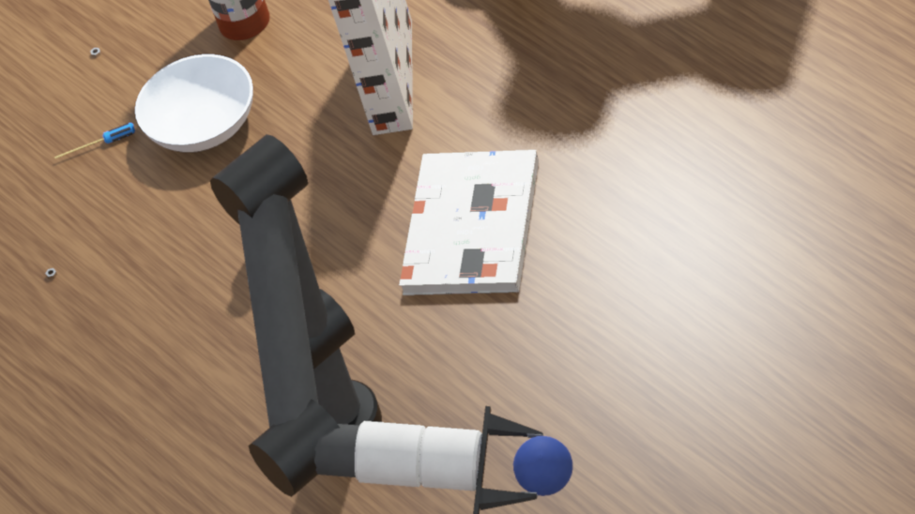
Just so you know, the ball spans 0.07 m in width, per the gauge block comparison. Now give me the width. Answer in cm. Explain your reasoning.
True span ≈ 7.0 cm, as given
So the width is 7.0 cm.
